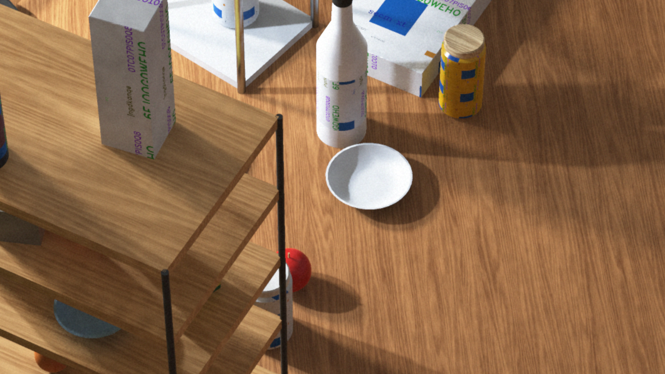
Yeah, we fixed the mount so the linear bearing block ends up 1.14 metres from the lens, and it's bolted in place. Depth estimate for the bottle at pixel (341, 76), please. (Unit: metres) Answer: 3.75 metres
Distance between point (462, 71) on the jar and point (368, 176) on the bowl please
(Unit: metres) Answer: 0.21 metres
